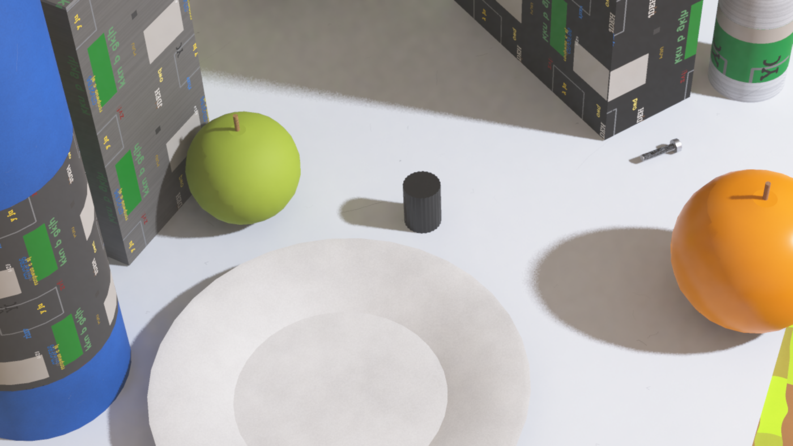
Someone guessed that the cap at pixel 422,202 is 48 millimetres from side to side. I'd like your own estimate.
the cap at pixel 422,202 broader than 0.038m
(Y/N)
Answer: N
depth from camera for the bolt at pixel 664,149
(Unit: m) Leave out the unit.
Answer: 0.859
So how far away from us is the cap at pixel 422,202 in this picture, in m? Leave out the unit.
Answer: 0.813
